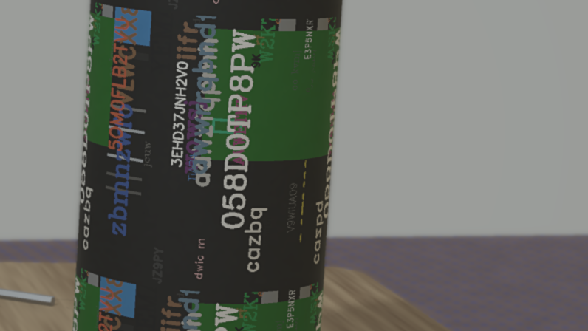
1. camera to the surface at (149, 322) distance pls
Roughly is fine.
23 inches.
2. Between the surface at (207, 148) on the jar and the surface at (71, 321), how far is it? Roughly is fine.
7 inches.
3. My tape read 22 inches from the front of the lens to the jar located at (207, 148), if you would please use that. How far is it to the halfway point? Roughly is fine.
11 inches.
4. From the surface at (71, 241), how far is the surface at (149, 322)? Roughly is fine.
178 inches.
